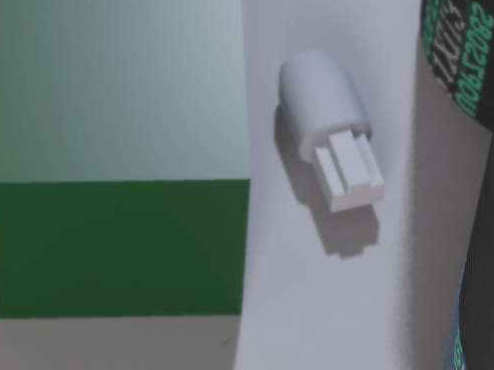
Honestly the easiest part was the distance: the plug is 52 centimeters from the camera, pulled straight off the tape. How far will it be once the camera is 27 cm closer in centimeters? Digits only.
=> 25
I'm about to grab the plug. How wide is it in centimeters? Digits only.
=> 1.7
